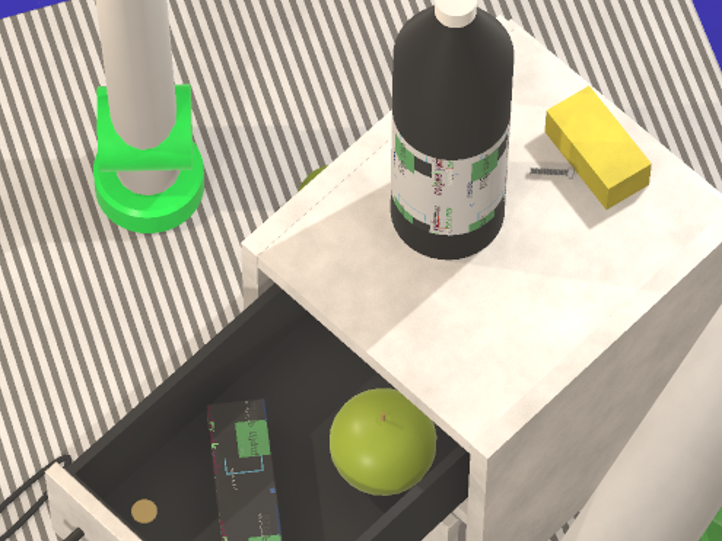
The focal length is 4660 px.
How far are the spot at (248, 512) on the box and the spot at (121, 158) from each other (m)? ~0.38 metres
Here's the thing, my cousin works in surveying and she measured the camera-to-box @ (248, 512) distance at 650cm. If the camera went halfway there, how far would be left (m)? 3.25 metres
